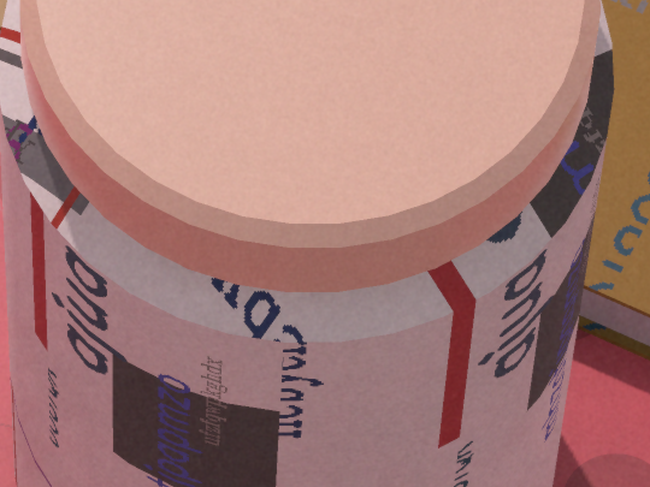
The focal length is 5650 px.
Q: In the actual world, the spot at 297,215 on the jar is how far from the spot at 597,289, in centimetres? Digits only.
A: 13.6
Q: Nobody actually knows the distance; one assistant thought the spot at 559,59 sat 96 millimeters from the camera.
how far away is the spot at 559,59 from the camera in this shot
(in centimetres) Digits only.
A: 64.1
